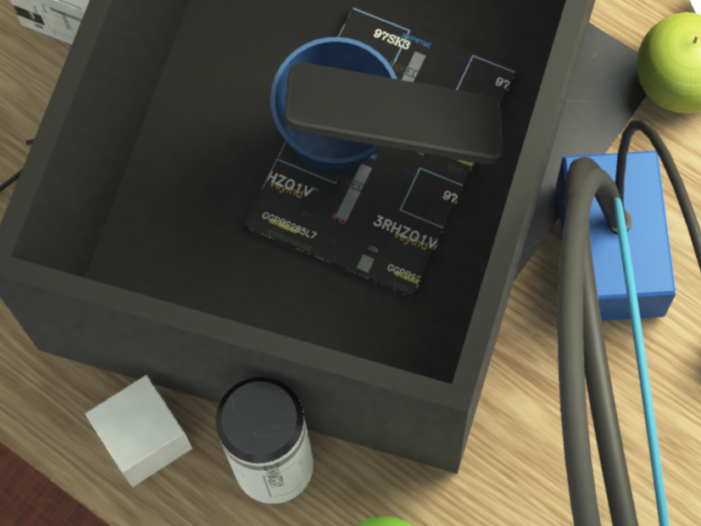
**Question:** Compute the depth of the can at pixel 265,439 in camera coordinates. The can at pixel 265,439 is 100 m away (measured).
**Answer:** About 101.2 cm, going by the photo. Is 100 m a typo?

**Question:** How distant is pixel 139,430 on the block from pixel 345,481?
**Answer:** roughly 14.3 cm

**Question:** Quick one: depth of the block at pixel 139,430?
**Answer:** roughly 110.4 cm

